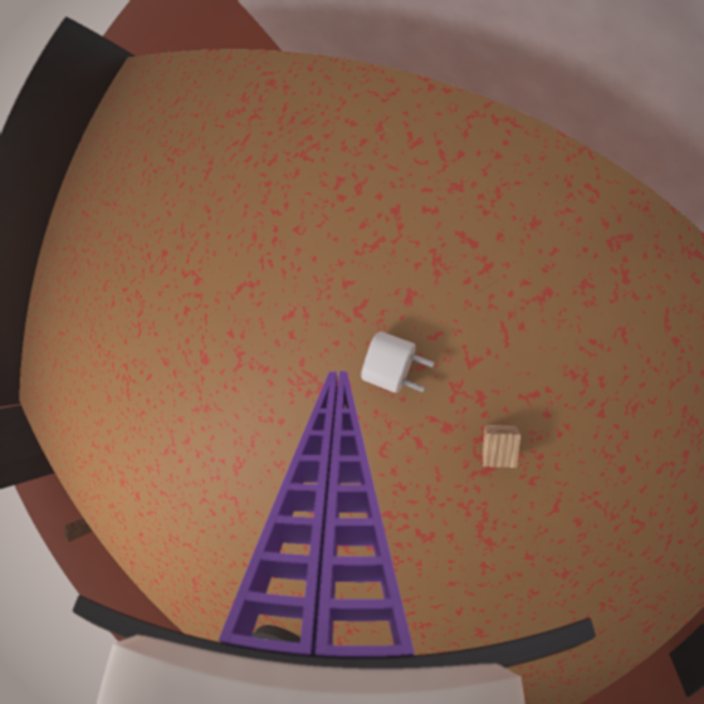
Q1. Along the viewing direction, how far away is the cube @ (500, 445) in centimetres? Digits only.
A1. 21

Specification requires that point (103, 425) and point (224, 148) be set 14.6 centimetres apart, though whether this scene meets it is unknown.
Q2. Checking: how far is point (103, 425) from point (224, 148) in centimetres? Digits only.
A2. 40.4

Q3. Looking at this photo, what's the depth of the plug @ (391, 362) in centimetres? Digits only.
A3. 23.1

